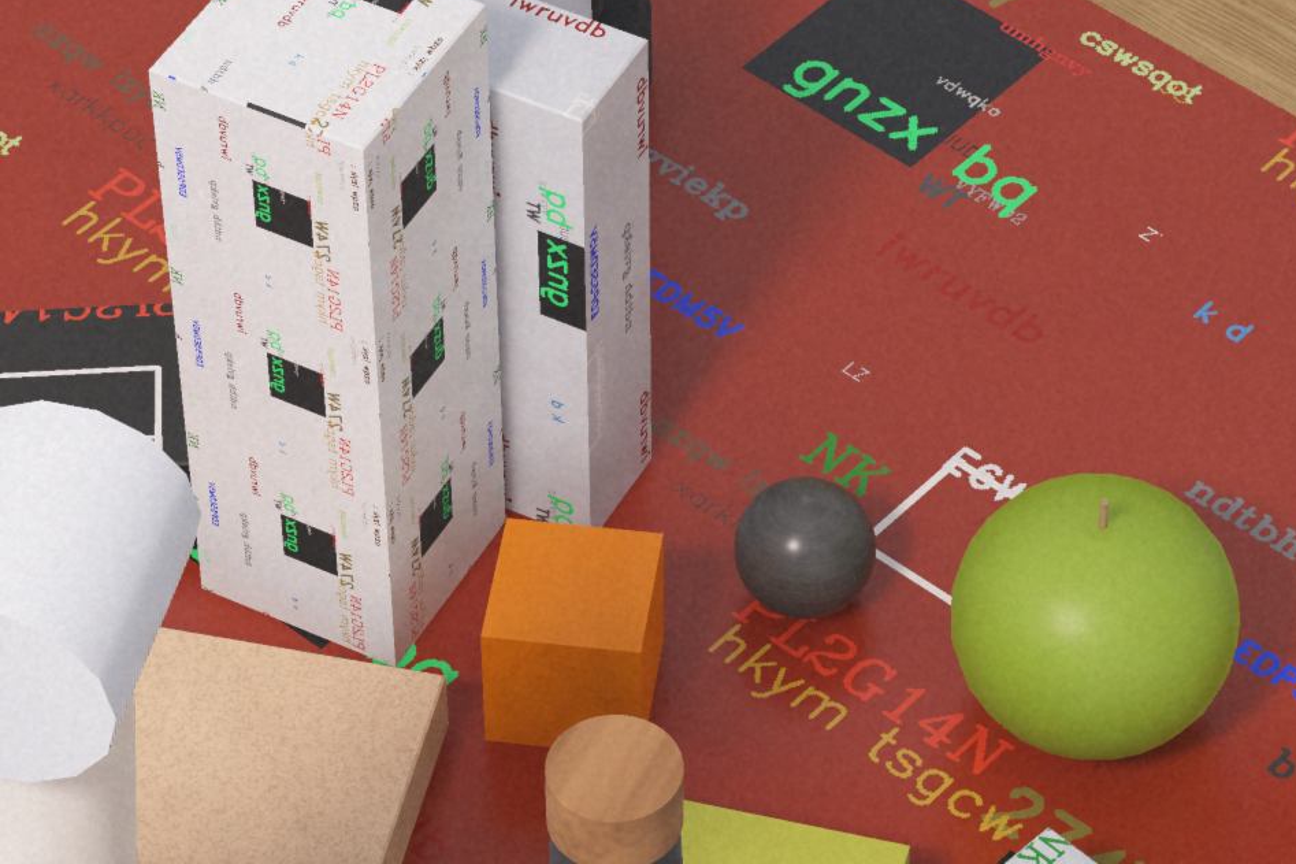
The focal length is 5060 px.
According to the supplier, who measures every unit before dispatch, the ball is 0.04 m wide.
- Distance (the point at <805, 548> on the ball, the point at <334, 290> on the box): 0.17 m
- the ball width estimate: 0.04 m
